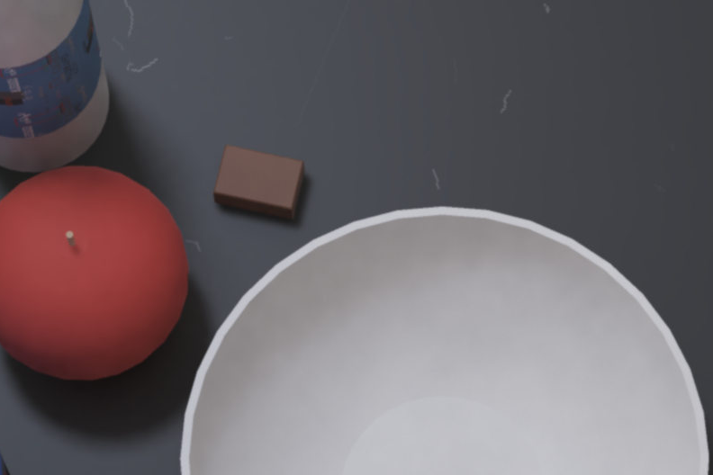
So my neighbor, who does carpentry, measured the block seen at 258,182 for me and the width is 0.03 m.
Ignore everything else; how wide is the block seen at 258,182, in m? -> 0.03 m
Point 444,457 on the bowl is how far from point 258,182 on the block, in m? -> 0.17 m
